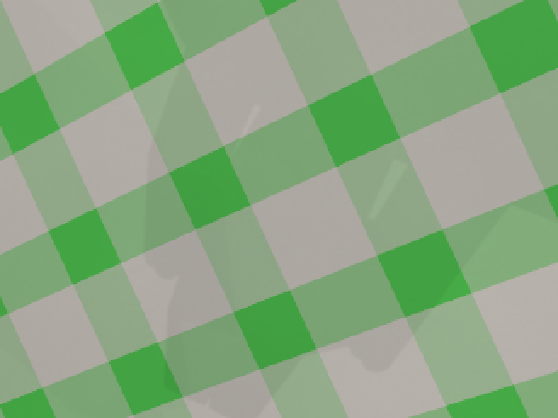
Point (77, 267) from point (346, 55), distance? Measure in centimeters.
Around 7 centimetres.
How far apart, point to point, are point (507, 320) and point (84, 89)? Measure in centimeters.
Around 9.2 centimetres.
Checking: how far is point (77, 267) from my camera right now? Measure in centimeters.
Around 14.2 centimetres.
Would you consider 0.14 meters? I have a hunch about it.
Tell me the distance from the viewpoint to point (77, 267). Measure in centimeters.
Around 14.2 centimetres.
